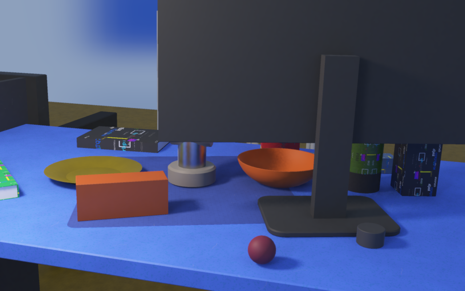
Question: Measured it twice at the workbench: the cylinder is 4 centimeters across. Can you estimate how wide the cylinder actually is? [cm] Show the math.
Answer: Actual size ≈ 4.0 cm (your figure)
So the width is 4.0 cm.
